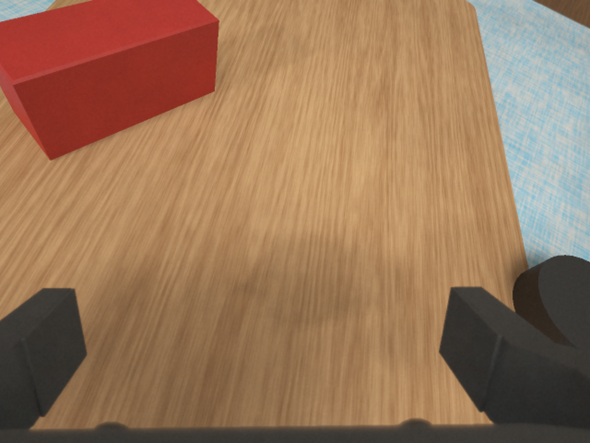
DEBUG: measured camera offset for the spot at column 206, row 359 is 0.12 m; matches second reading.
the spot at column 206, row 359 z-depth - 0.12 m
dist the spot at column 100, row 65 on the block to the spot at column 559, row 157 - 0.25 m
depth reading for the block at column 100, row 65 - 0.13 m
